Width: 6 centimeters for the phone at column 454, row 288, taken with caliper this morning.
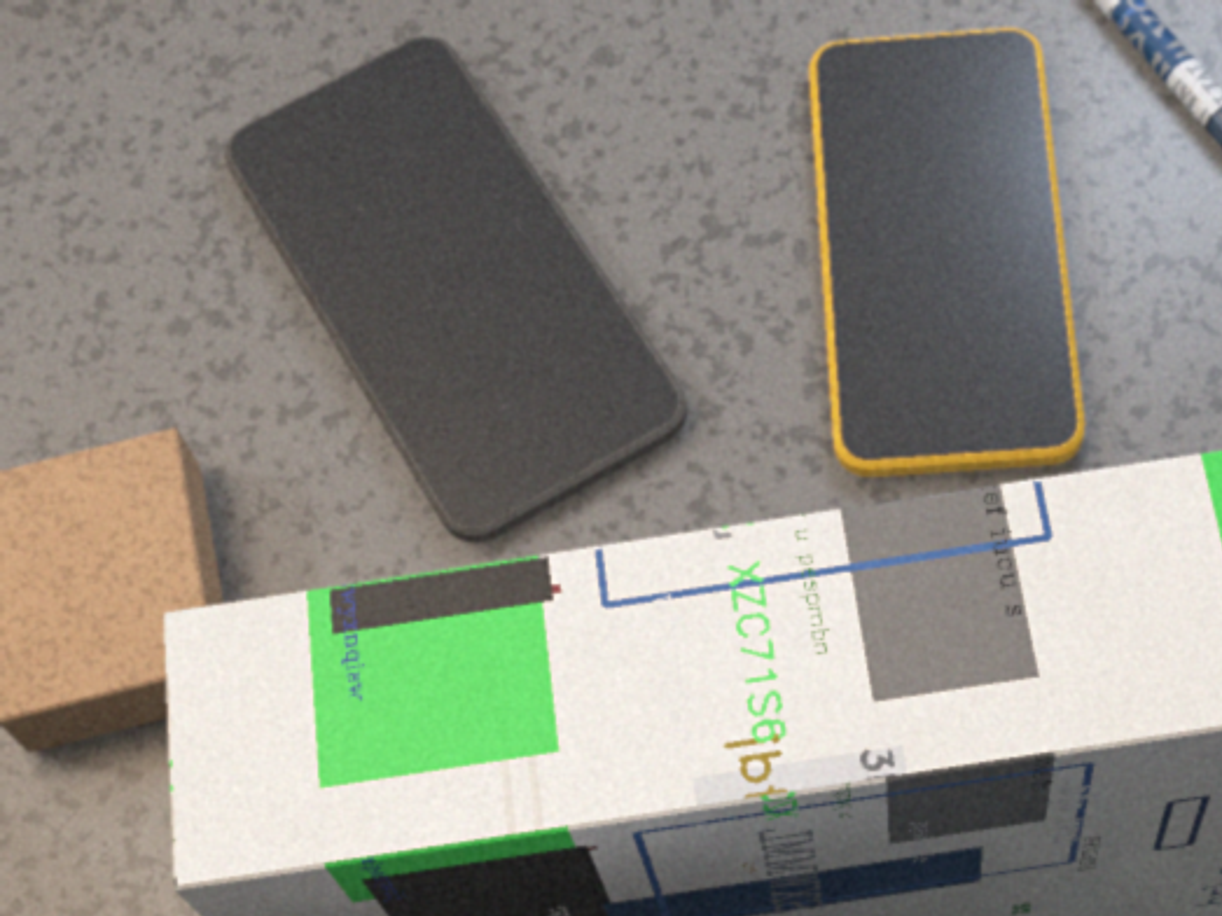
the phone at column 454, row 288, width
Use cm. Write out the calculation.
Real span = 6.0 cm (as stated)
No estimate is needed, so the answer is 6.0 cm.
